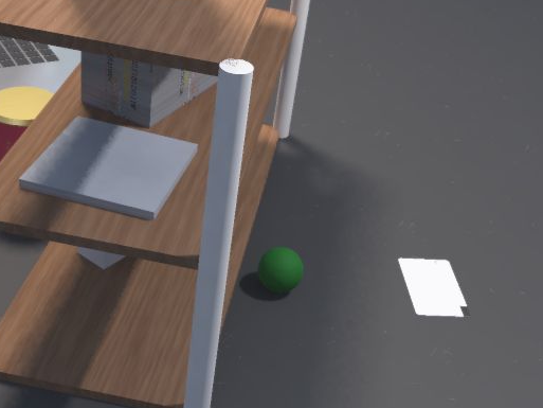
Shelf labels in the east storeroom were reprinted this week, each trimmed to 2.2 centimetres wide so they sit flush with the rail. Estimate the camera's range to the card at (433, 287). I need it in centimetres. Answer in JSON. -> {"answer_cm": 86.9}
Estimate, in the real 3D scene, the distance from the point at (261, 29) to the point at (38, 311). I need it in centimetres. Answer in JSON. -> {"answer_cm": 38.6}
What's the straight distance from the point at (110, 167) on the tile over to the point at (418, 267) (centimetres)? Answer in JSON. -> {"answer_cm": 36.3}
